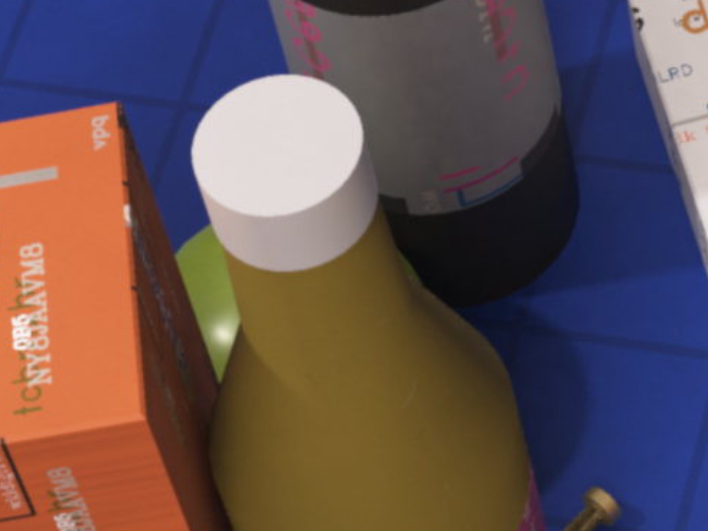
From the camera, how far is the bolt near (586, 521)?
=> 881 millimetres
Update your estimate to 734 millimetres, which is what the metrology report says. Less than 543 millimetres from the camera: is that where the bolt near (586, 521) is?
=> no
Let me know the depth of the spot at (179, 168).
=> 802 millimetres
